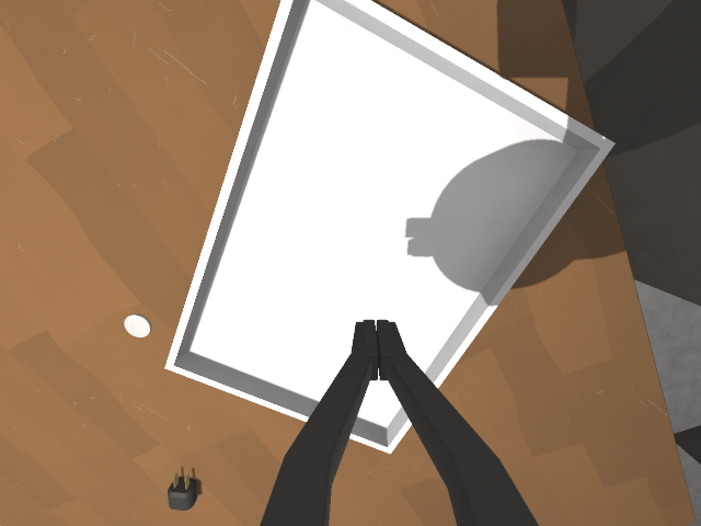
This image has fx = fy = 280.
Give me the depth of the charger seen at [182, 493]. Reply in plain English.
Looks like 31.2 cm.
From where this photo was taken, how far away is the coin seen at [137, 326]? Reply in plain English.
Approximately 26.3 cm.
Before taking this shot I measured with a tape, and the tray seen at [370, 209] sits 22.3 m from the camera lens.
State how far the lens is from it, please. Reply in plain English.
22.3 m can't be right. It looks like about 22.3 cm.
